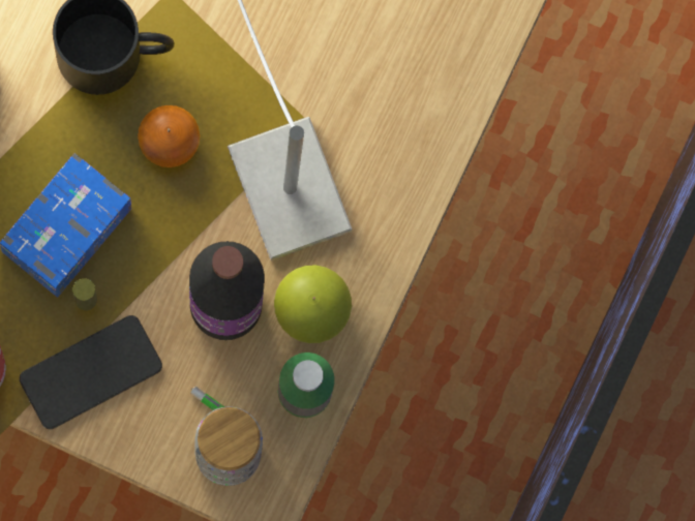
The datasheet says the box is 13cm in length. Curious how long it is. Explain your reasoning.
True size ≈ 13.0 cm, as given
No estimate is needed, so the answer is 13.0 cm.
